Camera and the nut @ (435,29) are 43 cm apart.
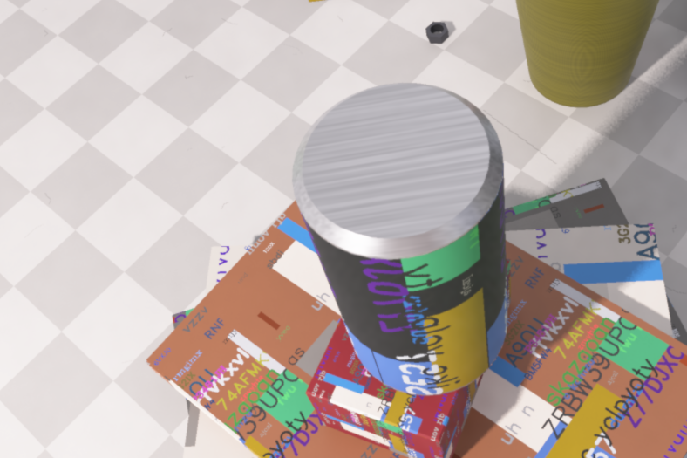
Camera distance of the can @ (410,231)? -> It's 19.4 cm away.
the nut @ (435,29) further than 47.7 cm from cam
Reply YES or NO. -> NO
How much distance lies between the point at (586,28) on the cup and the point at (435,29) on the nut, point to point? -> It comes to 10.5 cm.
